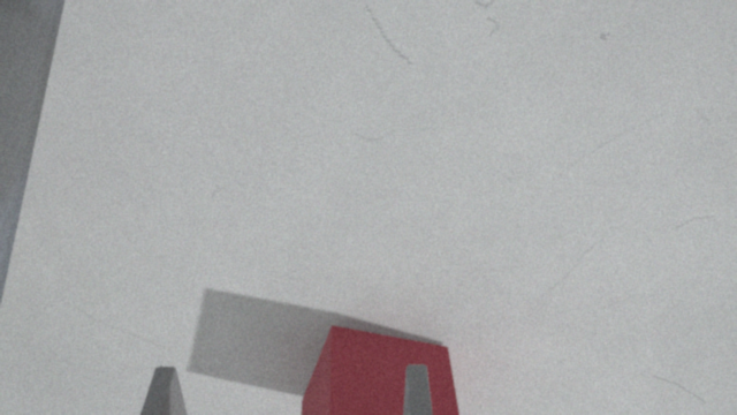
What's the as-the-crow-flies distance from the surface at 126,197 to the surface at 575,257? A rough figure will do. ~13 centimeters
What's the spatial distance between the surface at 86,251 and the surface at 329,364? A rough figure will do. ~8 centimeters
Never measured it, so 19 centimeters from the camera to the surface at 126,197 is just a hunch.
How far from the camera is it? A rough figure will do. ~18 centimeters
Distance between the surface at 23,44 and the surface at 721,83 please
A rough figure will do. ~17 centimeters
